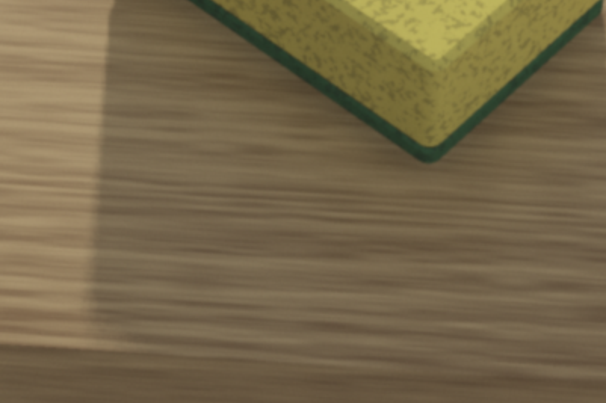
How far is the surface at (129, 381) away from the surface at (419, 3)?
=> 0.115 m.
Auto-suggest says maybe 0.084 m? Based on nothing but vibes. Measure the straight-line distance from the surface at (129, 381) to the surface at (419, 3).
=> 0.115 m.
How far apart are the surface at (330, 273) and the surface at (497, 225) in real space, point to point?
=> 0.044 m.
